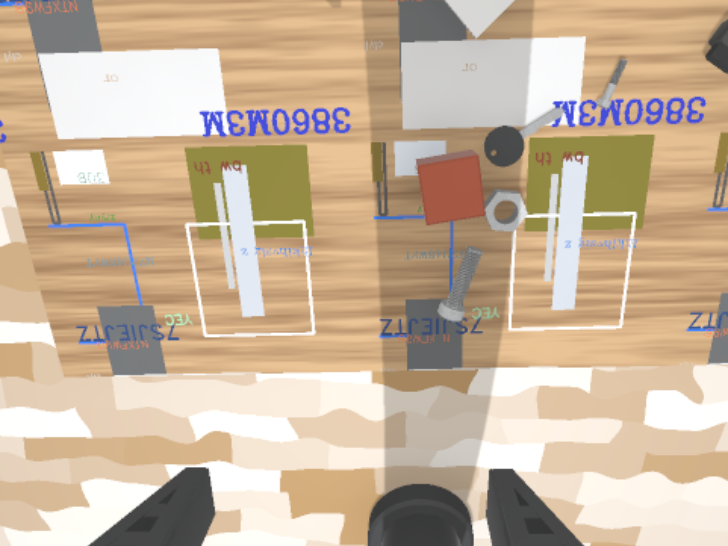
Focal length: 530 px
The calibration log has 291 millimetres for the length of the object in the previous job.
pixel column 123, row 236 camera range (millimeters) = 393
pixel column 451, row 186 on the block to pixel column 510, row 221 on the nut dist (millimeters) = 58
